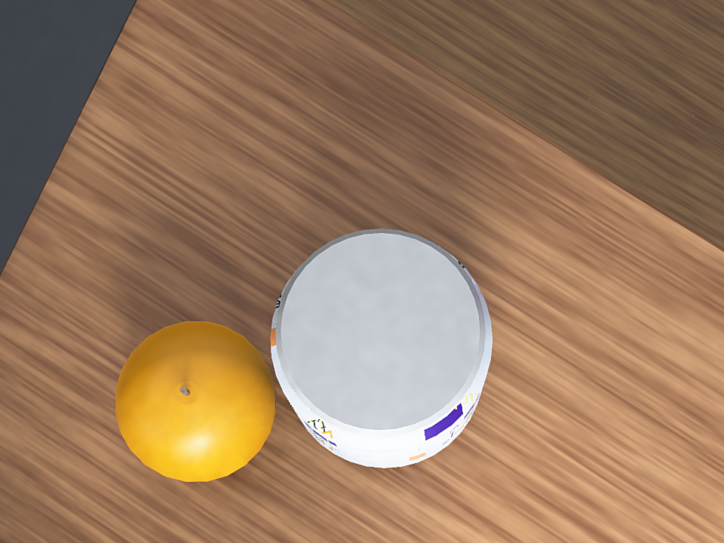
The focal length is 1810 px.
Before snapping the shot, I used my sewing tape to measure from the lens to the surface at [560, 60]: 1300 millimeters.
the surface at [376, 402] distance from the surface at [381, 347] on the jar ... 16 millimeters
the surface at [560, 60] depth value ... 1300 millimeters
